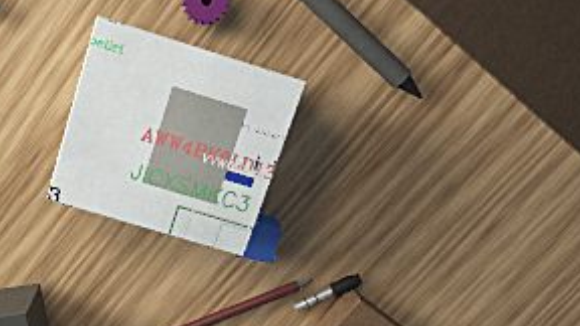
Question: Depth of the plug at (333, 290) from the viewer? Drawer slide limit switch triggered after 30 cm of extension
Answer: Approximately 44.6 cm.

